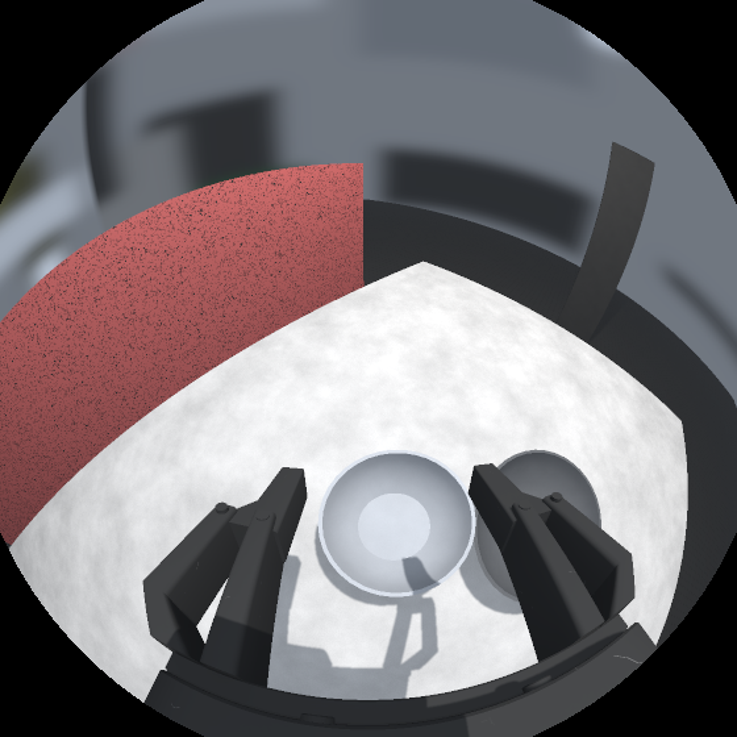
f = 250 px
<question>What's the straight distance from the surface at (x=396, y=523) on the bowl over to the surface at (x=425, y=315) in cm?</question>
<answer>~30.5 centimetres</answer>
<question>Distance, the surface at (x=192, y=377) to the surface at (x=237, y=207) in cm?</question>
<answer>~38.3 centimetres</answer>
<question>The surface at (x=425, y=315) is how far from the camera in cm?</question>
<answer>~38.7 centimetres</answer>
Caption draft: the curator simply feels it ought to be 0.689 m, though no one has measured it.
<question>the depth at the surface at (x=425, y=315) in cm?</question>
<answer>~38.7 centimetres</answer>
